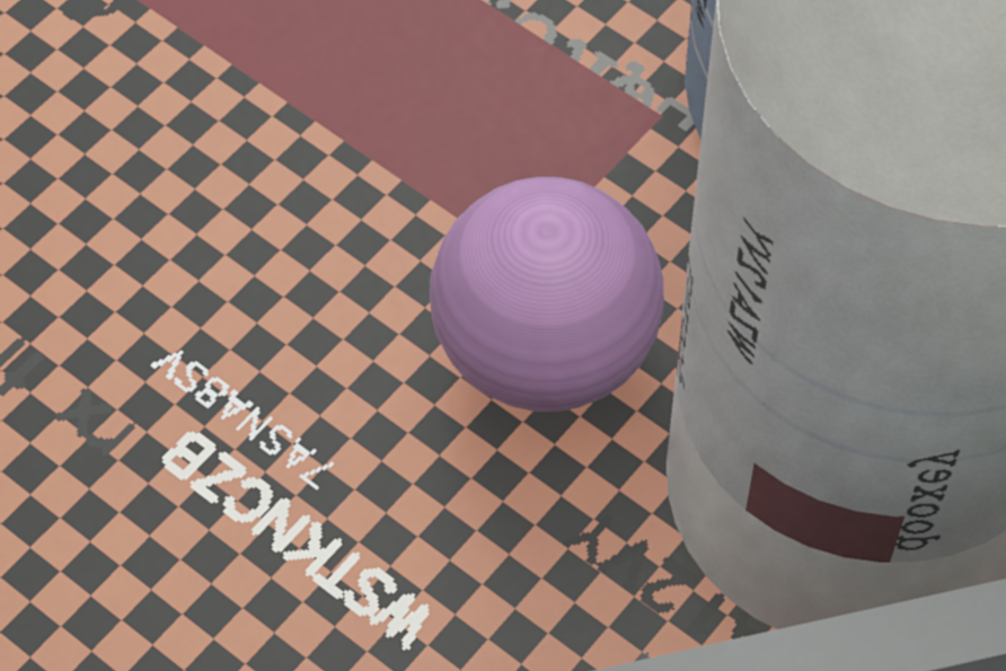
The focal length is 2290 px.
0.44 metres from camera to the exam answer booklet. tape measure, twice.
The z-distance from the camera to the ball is 0.43 metres.
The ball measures 0.05 metres across.
